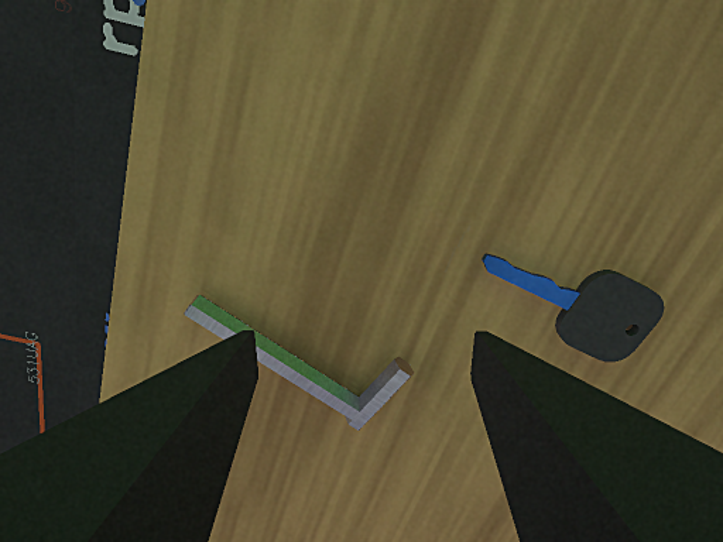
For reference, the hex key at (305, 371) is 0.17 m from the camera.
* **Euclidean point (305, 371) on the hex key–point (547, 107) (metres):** 0.129
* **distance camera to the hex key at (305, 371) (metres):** 0.17
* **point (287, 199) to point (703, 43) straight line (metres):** 0.142
